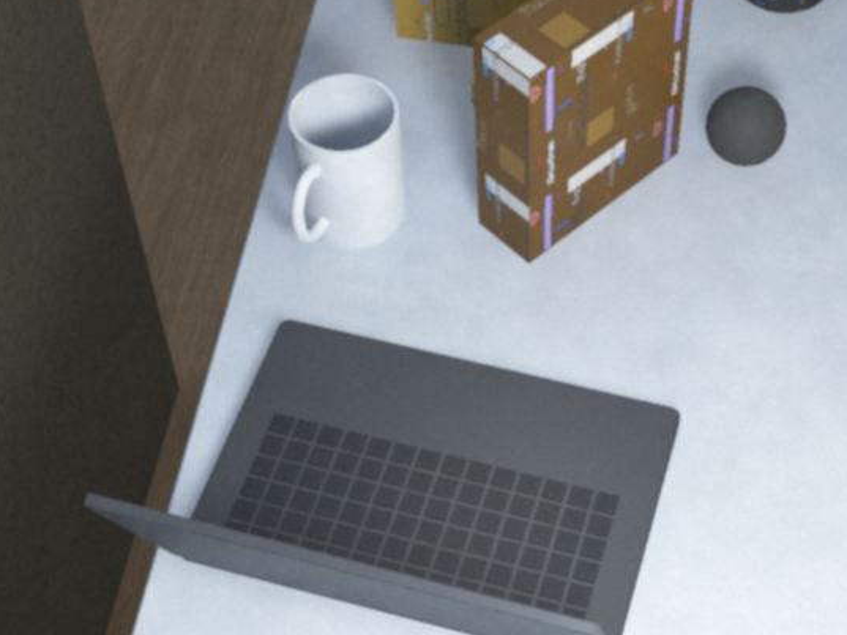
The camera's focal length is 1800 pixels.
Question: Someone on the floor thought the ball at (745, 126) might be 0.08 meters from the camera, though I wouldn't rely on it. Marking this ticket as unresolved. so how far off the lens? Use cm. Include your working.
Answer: Real size ≈ 6.5 cm
Edge pixels: (710, 108), (782, 144)
Size in the image = √((782 - 710)² + (144 - 108)²) = 80 px
Depth = focal length · real size / size in the image = 1800 · 6.5 / 80 = 146.2 cm
